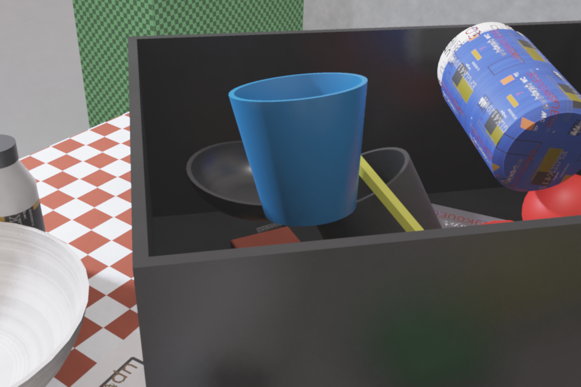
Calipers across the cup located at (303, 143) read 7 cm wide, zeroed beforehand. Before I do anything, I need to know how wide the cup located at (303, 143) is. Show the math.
Real span = 7.0 cm, as given
So the width is 7.0 cm.
